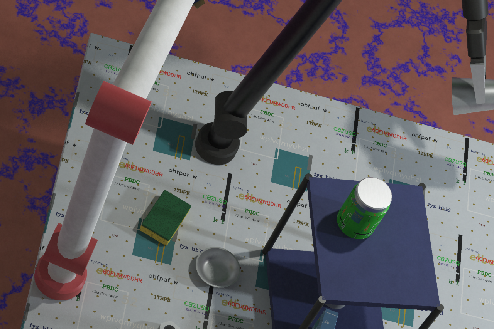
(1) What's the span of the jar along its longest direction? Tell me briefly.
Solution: 12 centimeters or so.
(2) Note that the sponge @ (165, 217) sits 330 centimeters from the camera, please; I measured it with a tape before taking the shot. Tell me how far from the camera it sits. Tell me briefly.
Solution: 330 centimeters from the camera.
